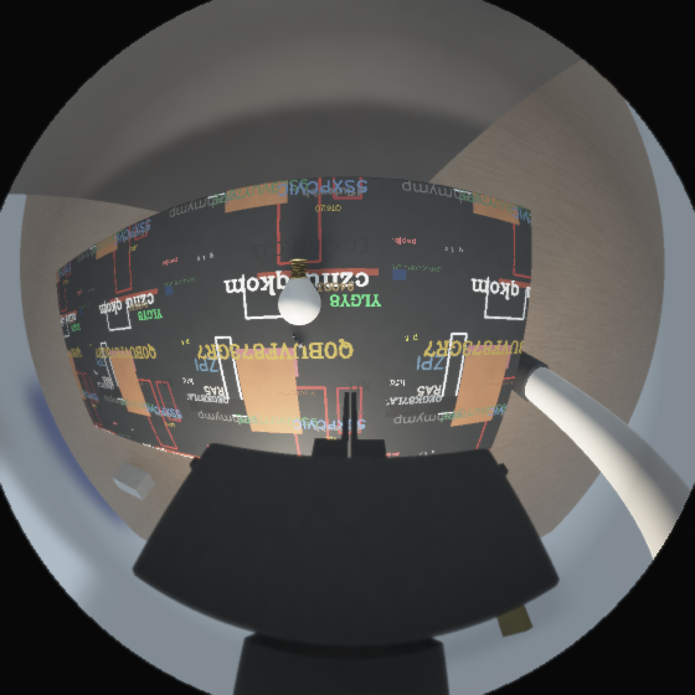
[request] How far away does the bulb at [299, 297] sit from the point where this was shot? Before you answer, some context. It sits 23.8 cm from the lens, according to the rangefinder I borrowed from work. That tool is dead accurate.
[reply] 23.8 cm.
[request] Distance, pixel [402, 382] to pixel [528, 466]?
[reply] 173.7 cm.
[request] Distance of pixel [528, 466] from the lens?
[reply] 118.9 cm.
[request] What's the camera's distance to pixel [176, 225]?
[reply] 24.2 cm.
